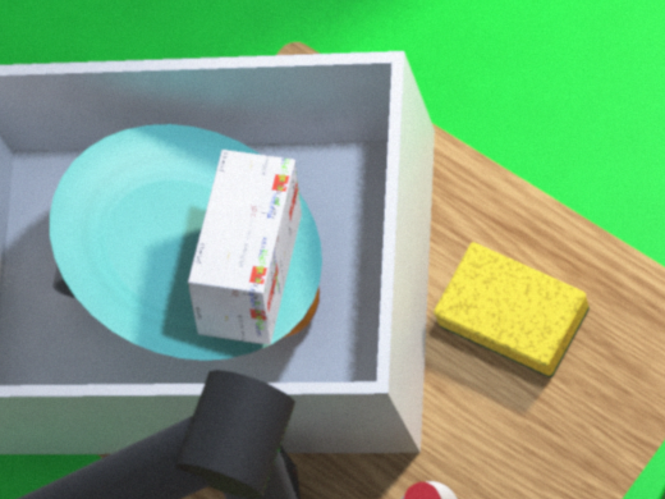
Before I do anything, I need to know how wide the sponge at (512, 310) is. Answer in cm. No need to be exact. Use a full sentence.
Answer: The width of the sponge at (512, 310) is 8 centimetres.
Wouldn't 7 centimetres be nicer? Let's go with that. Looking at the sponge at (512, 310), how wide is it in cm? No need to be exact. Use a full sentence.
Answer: The physical width of the sponge at (512, 310) comes out to 8 centimetres.
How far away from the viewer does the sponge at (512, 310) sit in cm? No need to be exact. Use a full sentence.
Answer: The depth of the sponge at (512, 310) is 244 centimetres.
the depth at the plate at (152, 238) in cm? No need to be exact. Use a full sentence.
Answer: The depth of the plate at (152, 238) is 243 centimetres.
